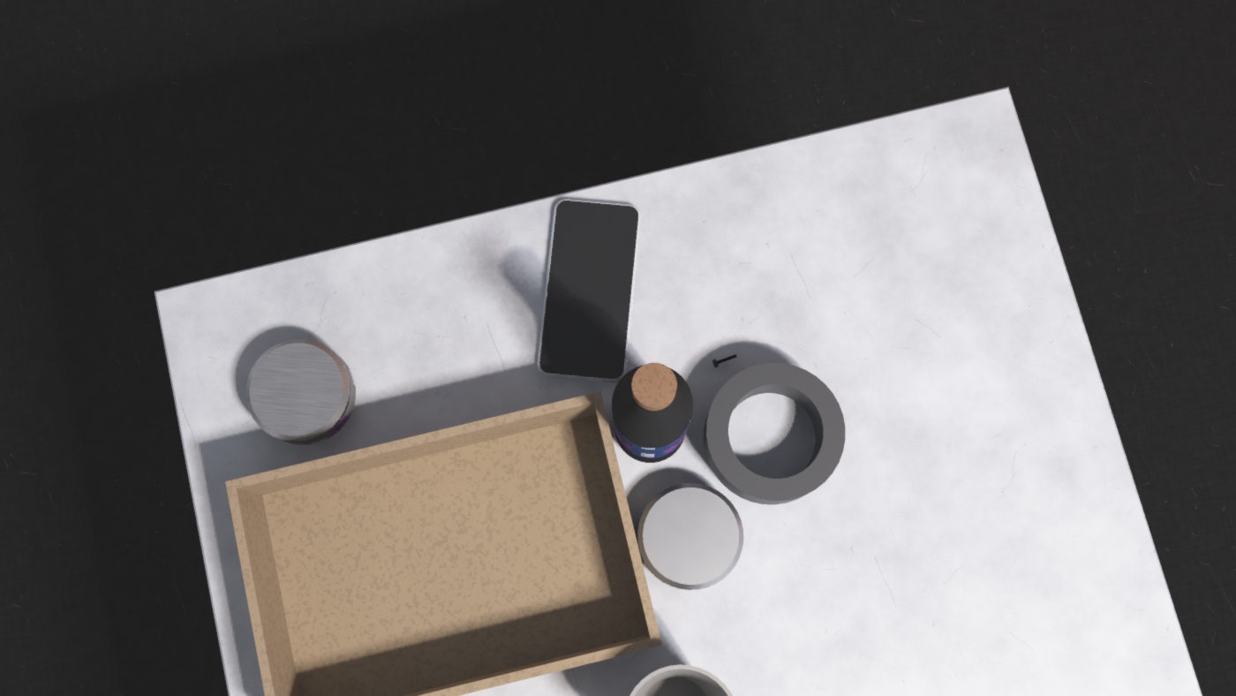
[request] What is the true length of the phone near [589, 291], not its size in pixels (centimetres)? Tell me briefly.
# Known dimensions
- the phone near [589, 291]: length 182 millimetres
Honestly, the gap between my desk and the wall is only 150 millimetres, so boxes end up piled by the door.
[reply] 18.2 centimeters end to end.
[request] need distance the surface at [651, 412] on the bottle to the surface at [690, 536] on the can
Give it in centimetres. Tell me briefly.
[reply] It comes to 22.4 centimeters.
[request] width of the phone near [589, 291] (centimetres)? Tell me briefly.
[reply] 8.9 centimeters
